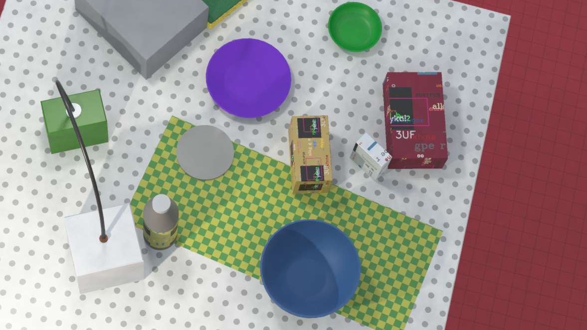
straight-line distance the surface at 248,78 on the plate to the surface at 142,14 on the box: 0.23 meters
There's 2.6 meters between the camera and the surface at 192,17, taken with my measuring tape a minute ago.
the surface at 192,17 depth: 2.6 meters
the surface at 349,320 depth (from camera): 2.55 meters
